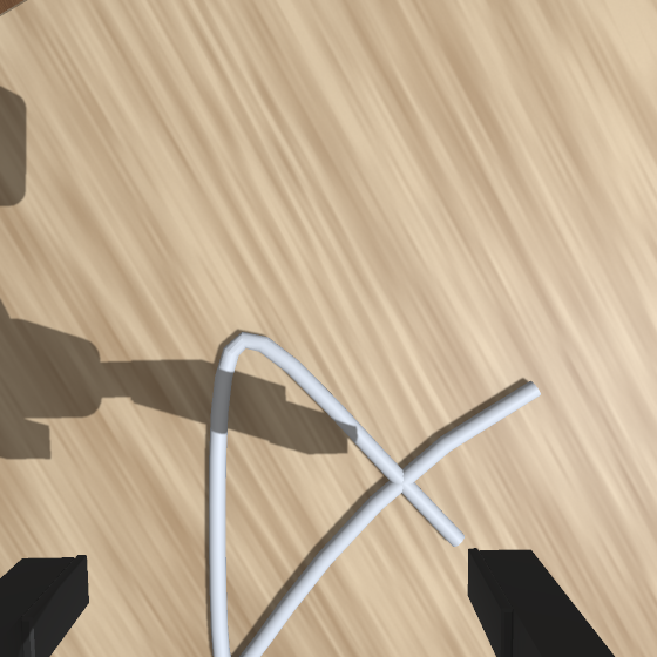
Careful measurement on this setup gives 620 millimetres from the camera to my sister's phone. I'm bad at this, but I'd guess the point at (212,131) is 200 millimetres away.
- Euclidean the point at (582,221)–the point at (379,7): 99 millimetres.
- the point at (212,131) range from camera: 189 millimetres.
